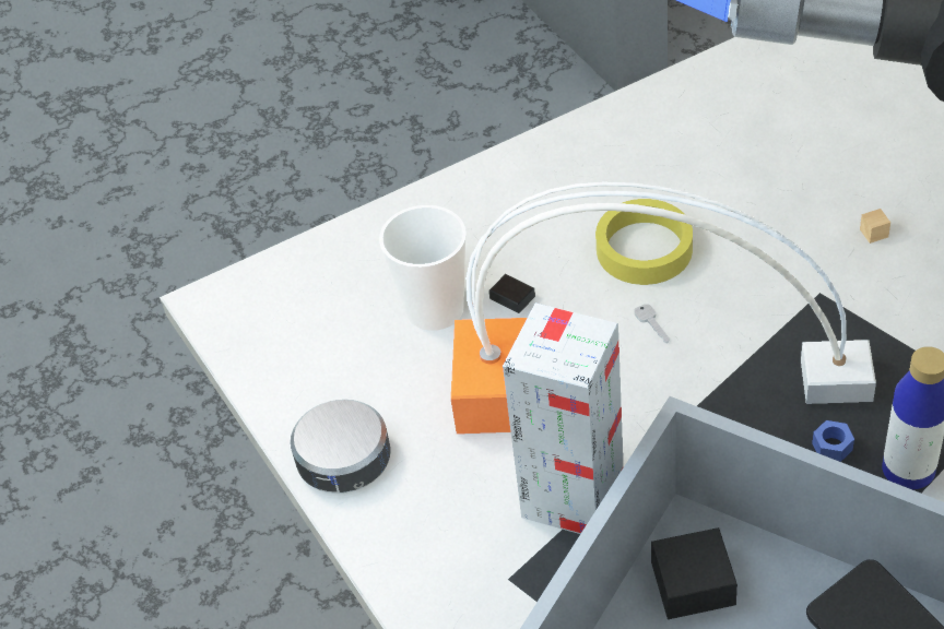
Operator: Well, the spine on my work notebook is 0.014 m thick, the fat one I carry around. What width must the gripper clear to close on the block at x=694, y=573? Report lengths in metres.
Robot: around 0.06 m
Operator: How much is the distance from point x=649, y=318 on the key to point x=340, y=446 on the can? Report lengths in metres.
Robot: around 0.33 m
